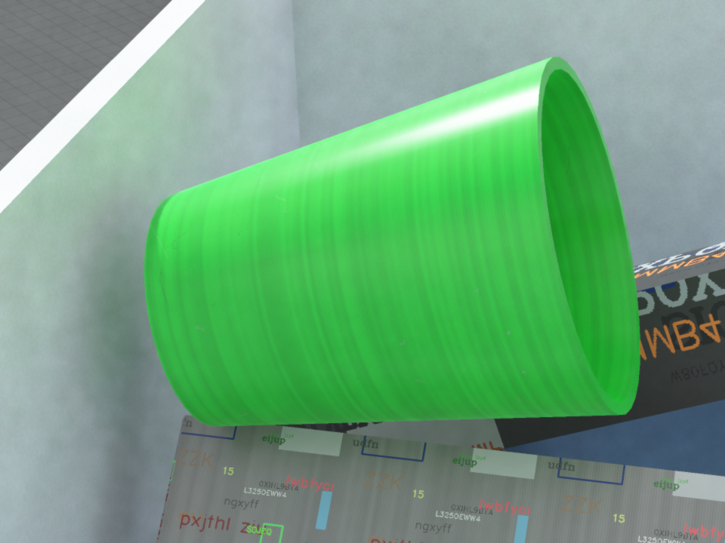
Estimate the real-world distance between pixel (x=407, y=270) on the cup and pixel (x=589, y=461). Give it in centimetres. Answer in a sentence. The vector from pixel (x=407, y=270) on the cup to pixel (x=589, y=461) has a length of 7.7 centimetres.
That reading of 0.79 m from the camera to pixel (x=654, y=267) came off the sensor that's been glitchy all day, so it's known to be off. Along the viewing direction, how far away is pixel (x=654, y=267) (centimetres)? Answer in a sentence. Seen from the camera, pixel (x=654, y=267) lies at a depth of 55.3 centimetres.
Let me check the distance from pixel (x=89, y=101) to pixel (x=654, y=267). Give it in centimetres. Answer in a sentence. Measured point to point, pixel (x=89, y=101) and pixel (x=654, y=267) are 17.5 centimetres apart.
